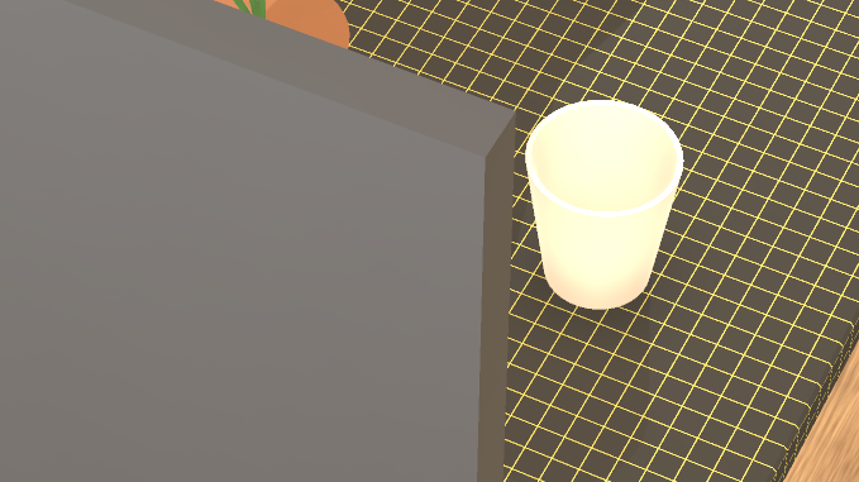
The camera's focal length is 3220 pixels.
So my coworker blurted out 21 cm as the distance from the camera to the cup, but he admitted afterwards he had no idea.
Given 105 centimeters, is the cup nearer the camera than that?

no

